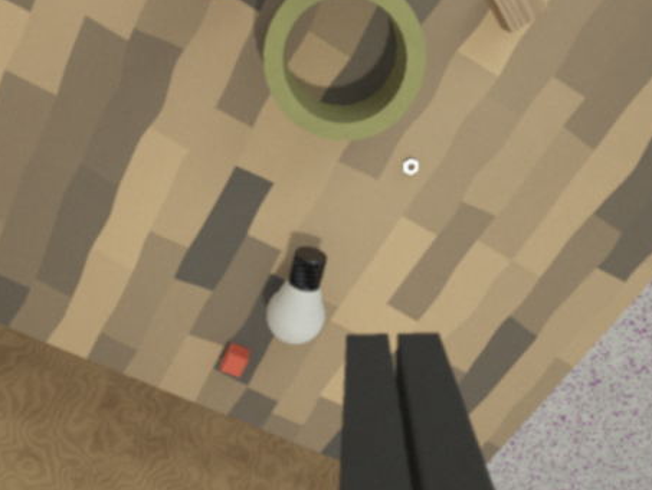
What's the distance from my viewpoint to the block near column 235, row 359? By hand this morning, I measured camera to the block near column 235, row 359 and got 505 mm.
Depth: 505 mm.
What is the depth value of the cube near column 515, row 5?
Depth: 381 mm.
